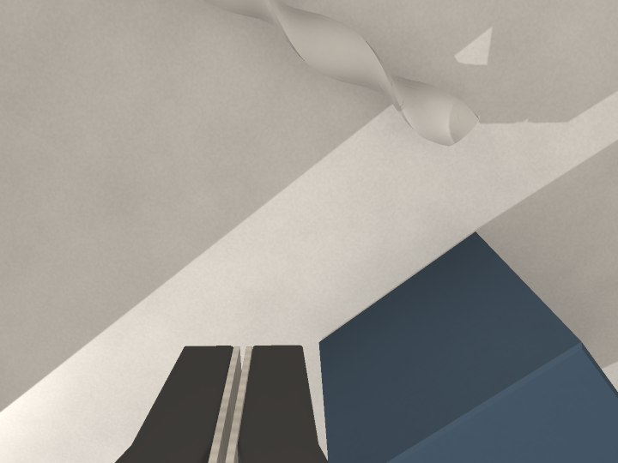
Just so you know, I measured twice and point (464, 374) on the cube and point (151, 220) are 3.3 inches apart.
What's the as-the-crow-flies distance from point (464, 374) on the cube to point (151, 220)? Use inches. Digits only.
3.3
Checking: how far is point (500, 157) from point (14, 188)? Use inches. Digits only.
4.8
